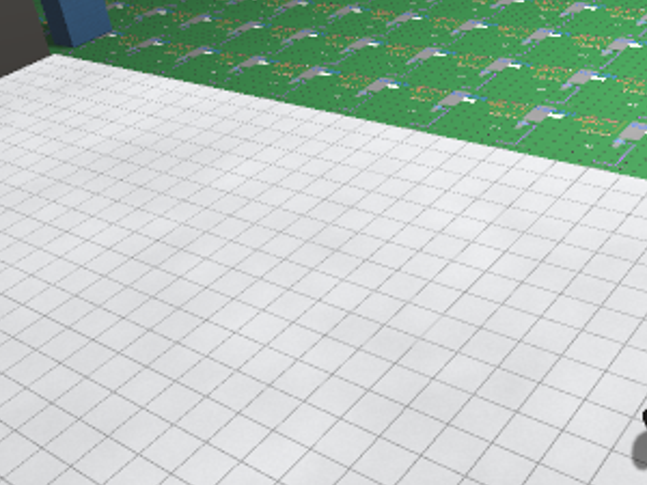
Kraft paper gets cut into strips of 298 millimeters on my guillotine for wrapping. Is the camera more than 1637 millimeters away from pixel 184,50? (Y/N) Y
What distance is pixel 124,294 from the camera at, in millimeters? 249 millimeters
